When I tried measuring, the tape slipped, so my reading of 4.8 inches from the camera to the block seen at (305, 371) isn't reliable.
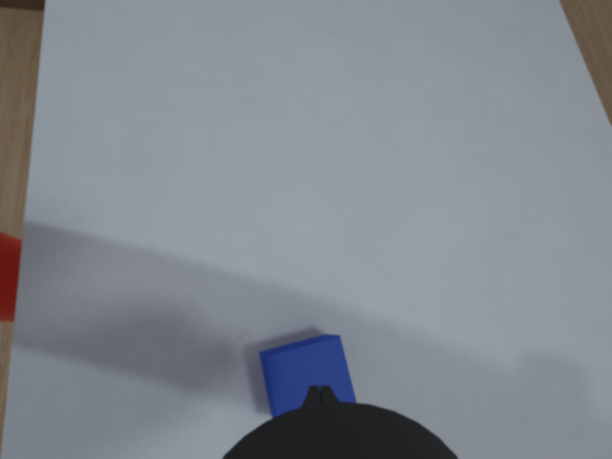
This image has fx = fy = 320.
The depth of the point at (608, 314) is 12.3 inches.
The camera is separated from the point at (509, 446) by 10.1 inches.
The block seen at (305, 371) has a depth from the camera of 8 inches.
